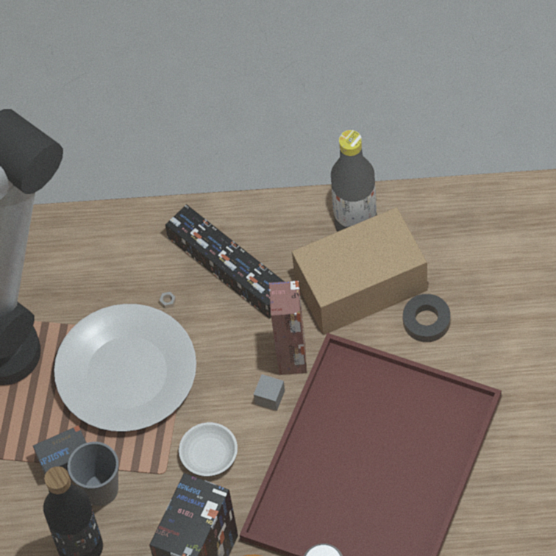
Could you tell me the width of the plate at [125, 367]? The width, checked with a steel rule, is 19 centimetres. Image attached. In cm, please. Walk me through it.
Physical size = 19.0 cm (from the question)
Answer: 19.0 cm
